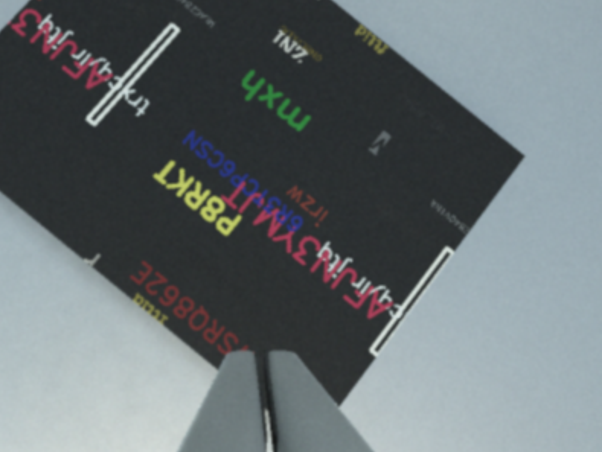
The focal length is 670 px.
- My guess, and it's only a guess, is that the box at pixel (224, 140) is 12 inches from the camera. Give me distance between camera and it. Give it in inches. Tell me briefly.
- Roughly 12.5 inches from the viewpoint.
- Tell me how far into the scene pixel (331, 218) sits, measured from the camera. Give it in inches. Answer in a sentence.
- Pixel (331, 218) sits about 12.7 inches away.
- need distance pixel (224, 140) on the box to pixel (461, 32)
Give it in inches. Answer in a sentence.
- They're about 5.9 inches apart.
